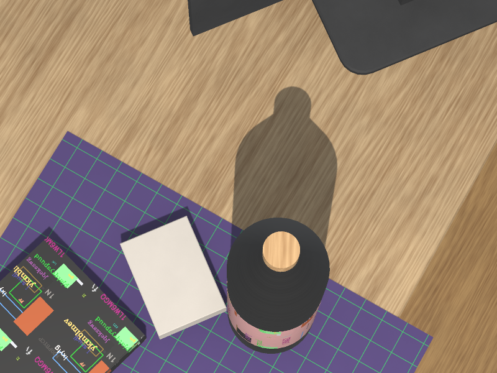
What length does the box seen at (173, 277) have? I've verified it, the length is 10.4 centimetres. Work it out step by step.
Actual size: about 10.4 cm, as given
Answer: 10.4 cm
